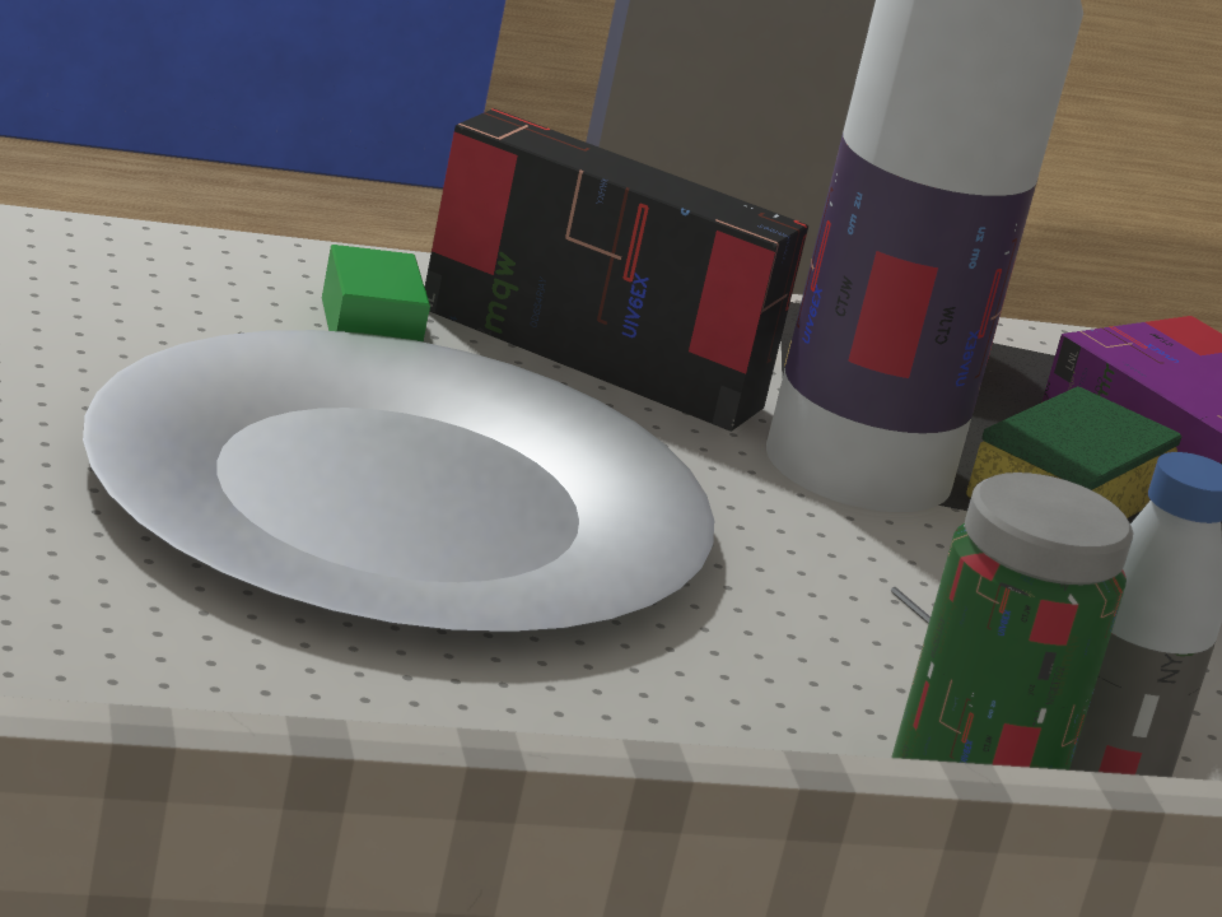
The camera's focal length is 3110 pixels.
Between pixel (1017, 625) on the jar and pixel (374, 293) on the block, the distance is 46.1cm.
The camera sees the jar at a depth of 106.2cm.
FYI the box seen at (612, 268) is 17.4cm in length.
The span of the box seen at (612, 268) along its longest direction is 17.4cm.
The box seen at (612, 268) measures 10.1cm across.
